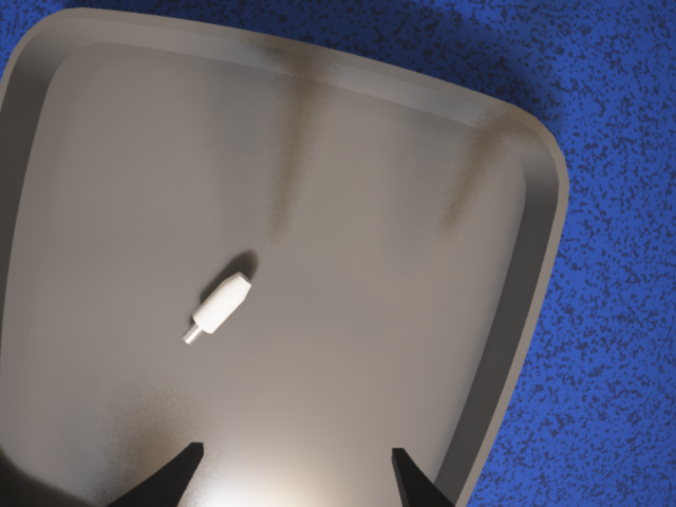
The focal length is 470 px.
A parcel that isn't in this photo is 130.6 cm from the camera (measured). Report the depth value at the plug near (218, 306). 18 cm.
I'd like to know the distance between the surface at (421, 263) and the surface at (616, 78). 13.8 cm.
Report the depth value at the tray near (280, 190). 18.9 cm.
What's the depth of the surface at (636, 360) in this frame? 20.5 cm.
